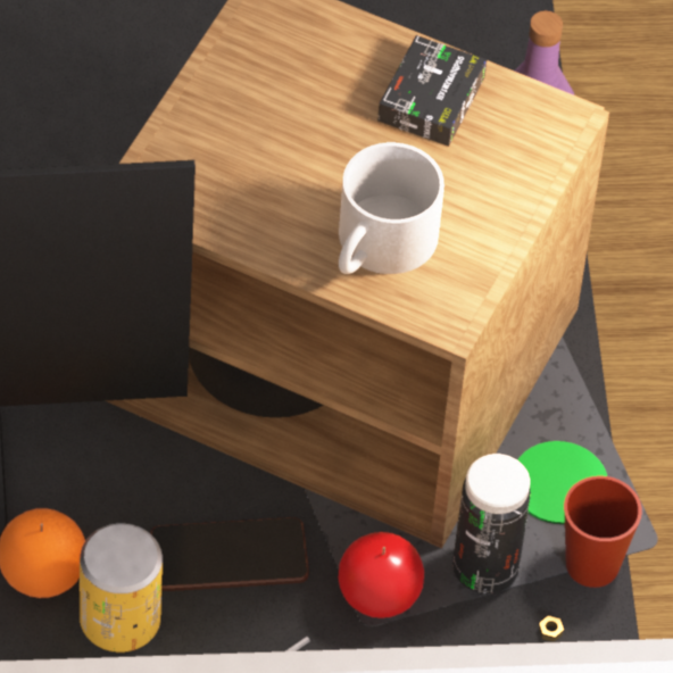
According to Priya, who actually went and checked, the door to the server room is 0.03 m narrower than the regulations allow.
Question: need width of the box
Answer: 0.07 m

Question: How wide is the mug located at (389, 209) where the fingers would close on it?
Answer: 0.09 m

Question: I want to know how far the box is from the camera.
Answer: 3.78 m

